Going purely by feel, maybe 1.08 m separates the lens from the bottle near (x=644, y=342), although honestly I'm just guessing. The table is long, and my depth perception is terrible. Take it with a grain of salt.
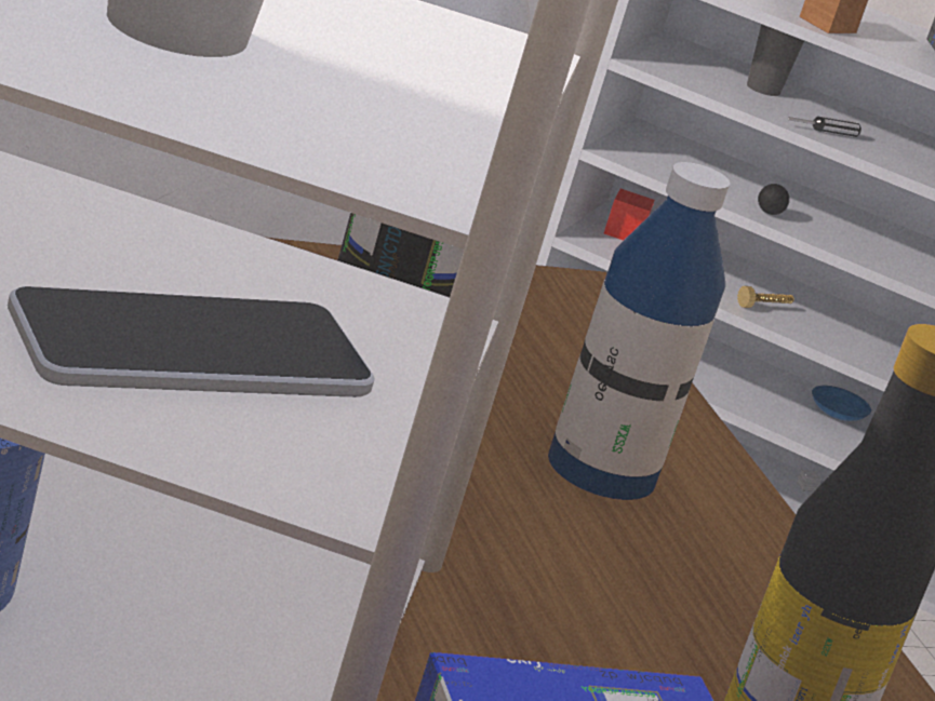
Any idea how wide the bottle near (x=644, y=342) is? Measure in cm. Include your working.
Distance: about 121.2 cm
Edges: (595, 311), (703, 348)
Apparent size = sqrt((703 - 595)^2 + (348 - 311)^2) = 114 px
Focal length: about 2340 px
Real size = distance * apparent size / focal length = 121.2 * 114 / 2340 = 5.9 cm
